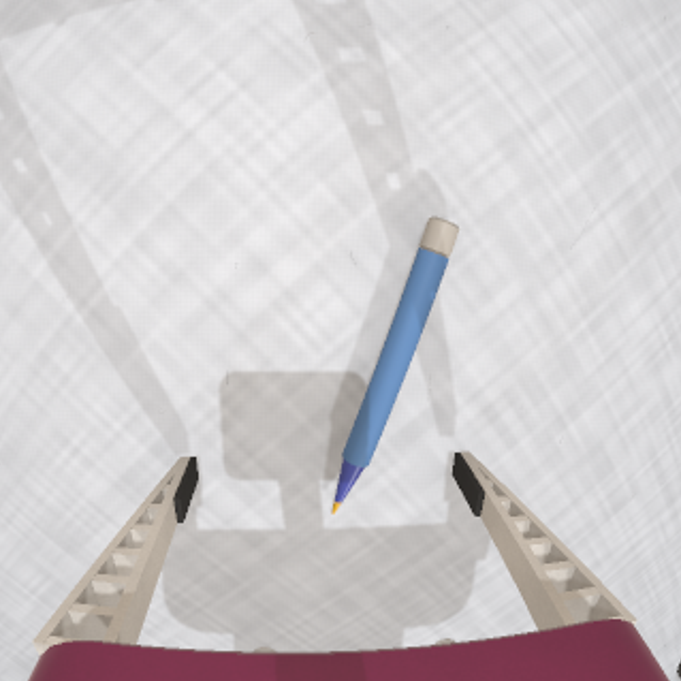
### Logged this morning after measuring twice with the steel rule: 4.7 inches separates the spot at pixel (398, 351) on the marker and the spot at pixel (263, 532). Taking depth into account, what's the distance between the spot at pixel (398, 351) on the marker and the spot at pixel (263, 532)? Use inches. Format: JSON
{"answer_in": 4.7}

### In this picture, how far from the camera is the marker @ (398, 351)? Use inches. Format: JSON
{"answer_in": 8}

